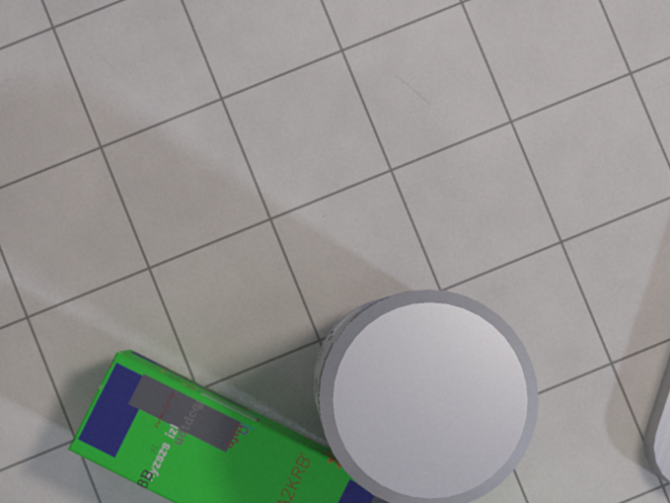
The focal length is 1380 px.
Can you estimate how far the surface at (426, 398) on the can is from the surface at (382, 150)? 151 mm.
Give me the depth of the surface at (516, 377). 413 mm.
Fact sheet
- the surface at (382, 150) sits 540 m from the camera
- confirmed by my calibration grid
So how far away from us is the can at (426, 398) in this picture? 412 mm.
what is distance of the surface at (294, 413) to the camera 532 mm.
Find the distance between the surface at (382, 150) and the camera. Roughly 538 mm. The 540 m figure must have the wrong number or unit.
